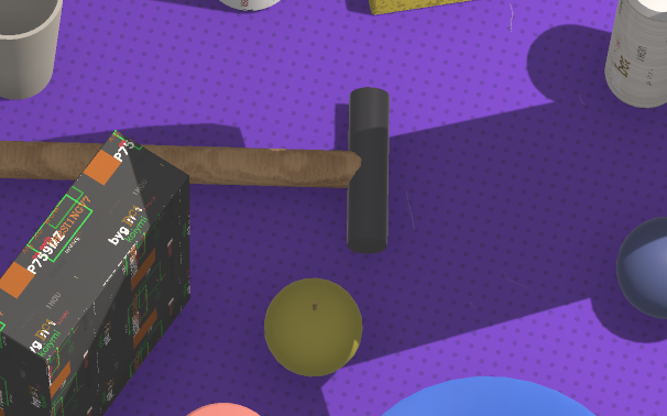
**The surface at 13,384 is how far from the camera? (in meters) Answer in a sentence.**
Relative to the camera, the surface at 13,384 sits at a depth of 2.46 m.

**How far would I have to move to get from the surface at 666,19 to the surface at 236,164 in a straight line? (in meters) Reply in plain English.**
Straight-line distance, the surface at 666,19 to the surface at 236,164: 0.3 m.

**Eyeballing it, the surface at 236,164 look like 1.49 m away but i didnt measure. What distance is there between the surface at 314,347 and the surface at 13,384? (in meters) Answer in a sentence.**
The vector from the surface at 314,347 to the surface at 13,384 has a length of 0.21 m.

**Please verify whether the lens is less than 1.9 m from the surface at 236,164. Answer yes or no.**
no

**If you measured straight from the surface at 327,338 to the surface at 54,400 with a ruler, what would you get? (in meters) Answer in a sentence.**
The Euclidean distance from the surface at 327,338 to the surface at 54,400 measures 0.2 m.

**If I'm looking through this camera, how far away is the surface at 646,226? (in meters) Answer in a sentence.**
The surface at 646,226 is at a depth of 2.59 m.

